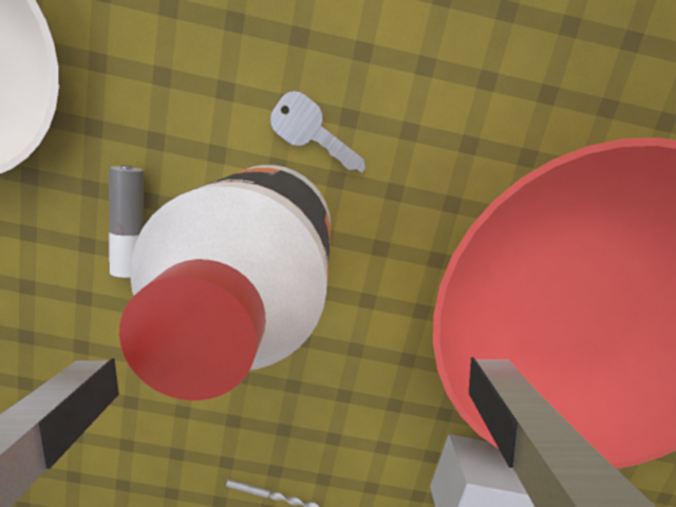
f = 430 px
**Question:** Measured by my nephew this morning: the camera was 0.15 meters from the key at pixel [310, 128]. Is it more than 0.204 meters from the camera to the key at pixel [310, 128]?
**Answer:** nope

